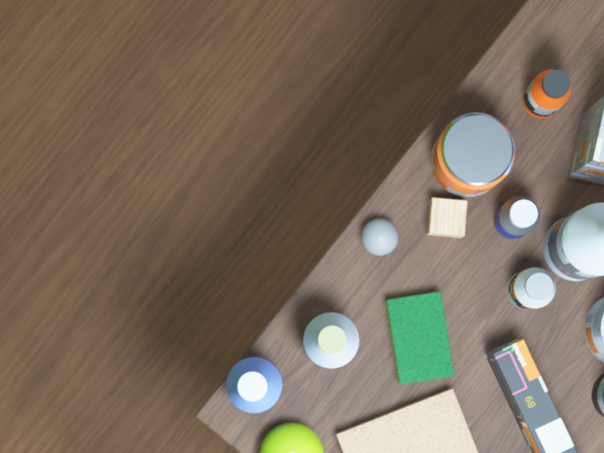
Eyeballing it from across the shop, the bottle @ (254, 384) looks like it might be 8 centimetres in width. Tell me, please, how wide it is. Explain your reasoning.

Distance ≈ 197.4 cm
Edges: (226, 384), (282, 384)
Size in the image = 282 − 226 = 56 px
Focal length ≈ 1840 px
Physical size = distance × size in the image ÷ focal length = 197.4 × 56 ÷ 1840 = 6.0 cm
